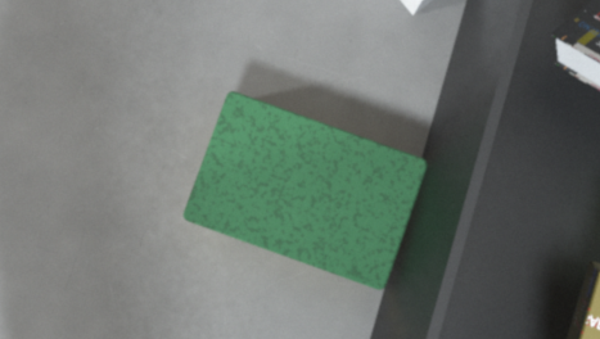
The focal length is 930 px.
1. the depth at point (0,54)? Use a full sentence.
Seen from the camera, point (0,54) lies at a depth of 20.9 inches.
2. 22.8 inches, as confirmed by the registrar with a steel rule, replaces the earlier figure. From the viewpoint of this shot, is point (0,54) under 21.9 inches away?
Nope.
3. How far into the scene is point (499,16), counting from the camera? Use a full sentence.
The camera sees point (499,16) at a depth of 17.5 inches.
